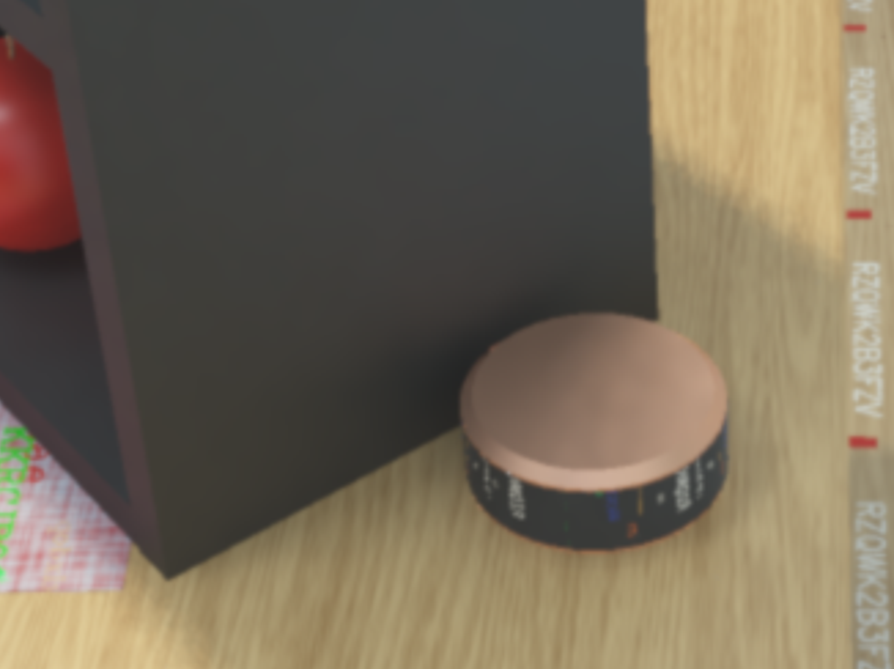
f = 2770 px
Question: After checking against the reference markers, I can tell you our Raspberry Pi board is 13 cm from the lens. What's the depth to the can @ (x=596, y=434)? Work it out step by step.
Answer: Physical size ≈ 8.3 cm
Opposite edges: (462, 433), (728, 433)
Size in the image = 728 − 462 = 266 px
Depth = focal length × physical size ÷ size in the image = 2770 × 8.3 ÷ 266 = 86.4 cm
